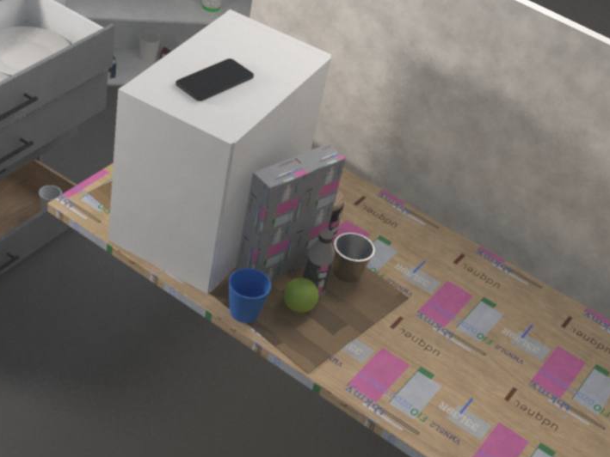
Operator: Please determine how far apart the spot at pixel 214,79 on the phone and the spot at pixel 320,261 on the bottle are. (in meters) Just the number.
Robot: 0.43
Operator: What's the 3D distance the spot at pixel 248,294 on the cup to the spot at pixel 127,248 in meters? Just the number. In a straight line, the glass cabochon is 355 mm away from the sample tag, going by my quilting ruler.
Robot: 0.29
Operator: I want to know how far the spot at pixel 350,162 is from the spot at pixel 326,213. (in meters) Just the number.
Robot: 0.5
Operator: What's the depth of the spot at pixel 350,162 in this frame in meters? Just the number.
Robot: 2.75
